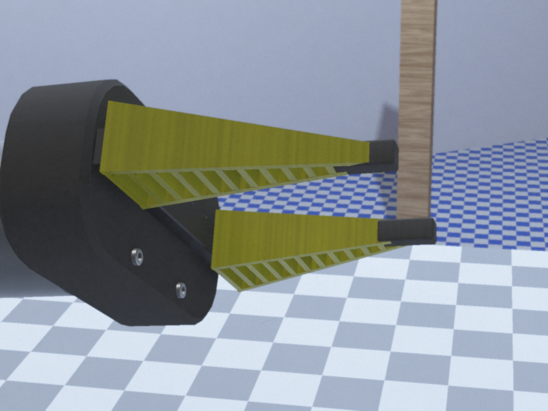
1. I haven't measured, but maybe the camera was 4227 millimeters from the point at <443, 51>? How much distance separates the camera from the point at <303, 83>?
3296 millimeters
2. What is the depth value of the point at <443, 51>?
3438 millimeters
